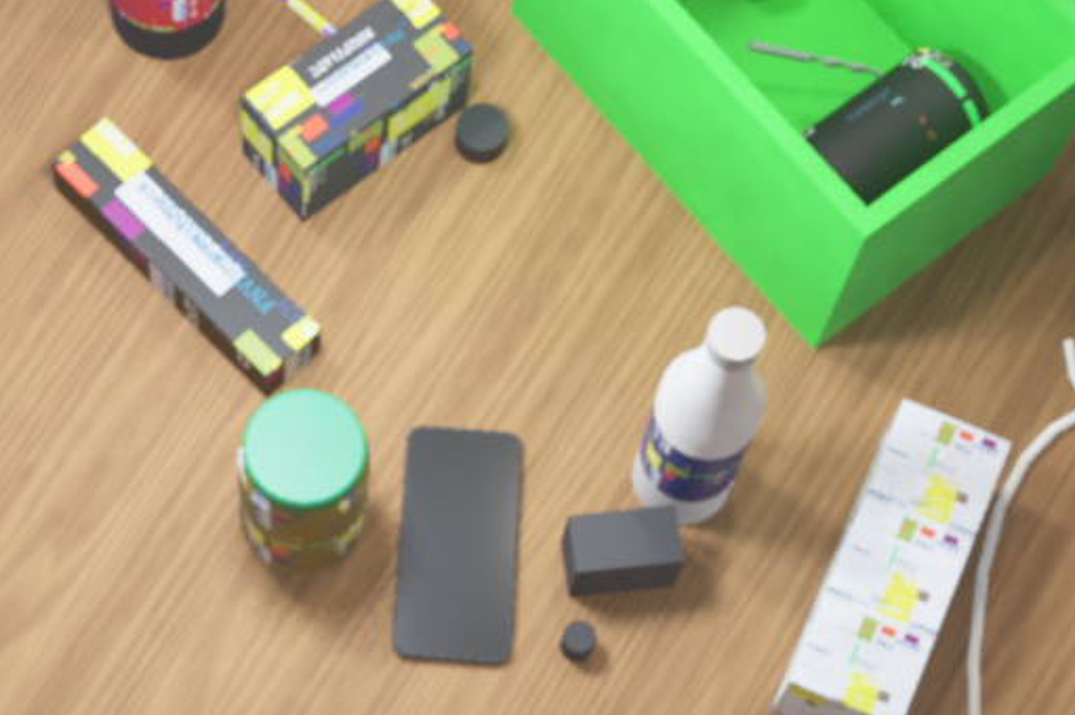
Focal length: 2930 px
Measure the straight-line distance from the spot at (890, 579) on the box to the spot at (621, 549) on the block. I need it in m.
0.16 meters
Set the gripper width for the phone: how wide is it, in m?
0.07 meters
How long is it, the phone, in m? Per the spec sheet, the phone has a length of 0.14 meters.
0.14 meters
